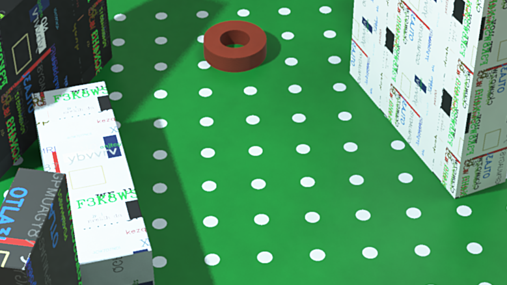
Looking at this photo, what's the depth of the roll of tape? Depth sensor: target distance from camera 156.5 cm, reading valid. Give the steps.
Depth: about 156.5 cm (as stated)
So the depth is 156.5 cm.
